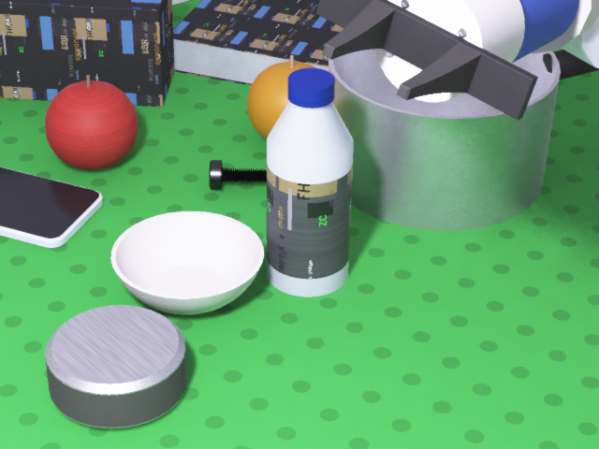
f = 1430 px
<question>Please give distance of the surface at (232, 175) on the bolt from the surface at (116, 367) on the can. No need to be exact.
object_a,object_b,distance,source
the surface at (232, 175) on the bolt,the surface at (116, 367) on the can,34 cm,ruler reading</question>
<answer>34 cm</answer>
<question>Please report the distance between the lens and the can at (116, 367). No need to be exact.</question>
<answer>about 112 cm</answer>
